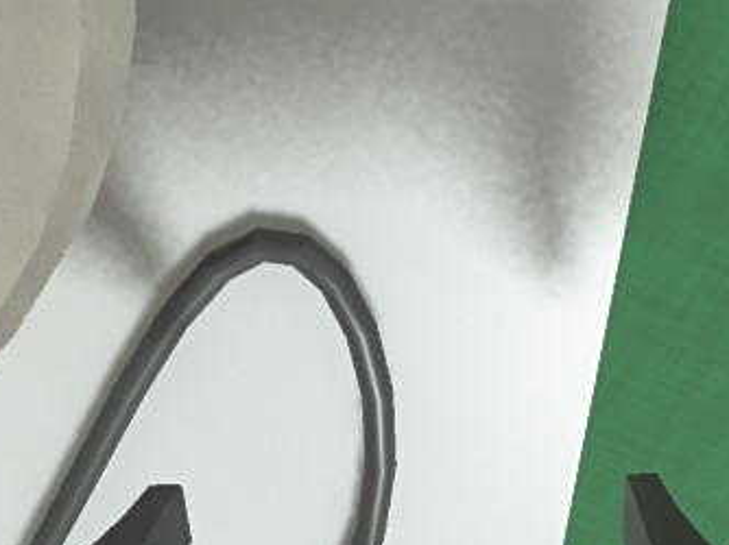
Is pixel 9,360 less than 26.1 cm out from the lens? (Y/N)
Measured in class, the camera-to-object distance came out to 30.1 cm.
N

